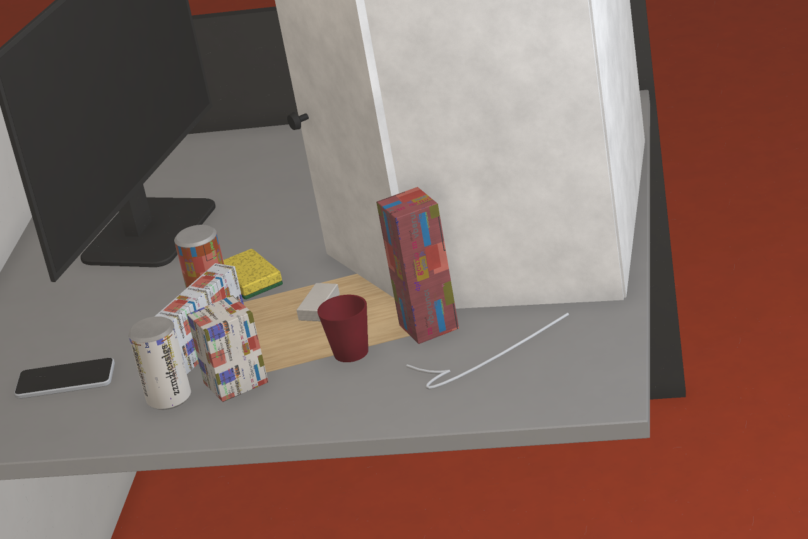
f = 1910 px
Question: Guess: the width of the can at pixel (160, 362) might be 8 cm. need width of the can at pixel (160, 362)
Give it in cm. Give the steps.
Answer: Depth ≈ 271.5 cm
Edges: (137, 368), (182, 357)
Apparent size = √((182 − 137)² + (368 − 357)²) = 46 px
Physical size = depth × apparent size ÷ focal length = 271.5 × 46 ÷ 1910 = 6.5 cm
